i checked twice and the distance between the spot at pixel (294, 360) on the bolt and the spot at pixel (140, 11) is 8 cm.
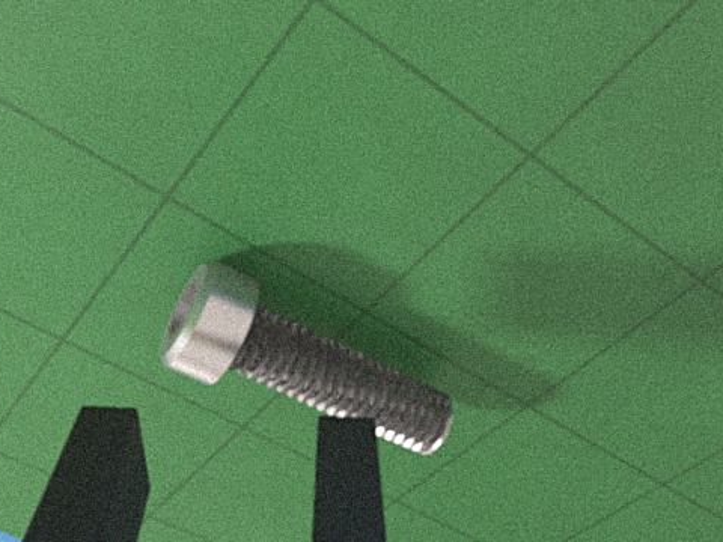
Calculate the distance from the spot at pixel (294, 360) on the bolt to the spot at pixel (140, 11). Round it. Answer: It's 8 cm.
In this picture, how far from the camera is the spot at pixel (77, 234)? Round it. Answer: Depth: 18 cm.
